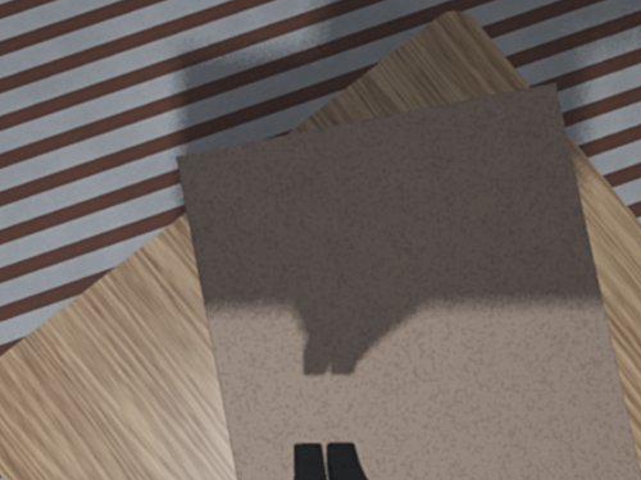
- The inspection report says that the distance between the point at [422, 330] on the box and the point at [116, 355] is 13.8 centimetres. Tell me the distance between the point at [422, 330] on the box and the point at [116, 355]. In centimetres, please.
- 13.8 centimetres
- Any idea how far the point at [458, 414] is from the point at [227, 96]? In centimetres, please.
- 16.4 centimetres
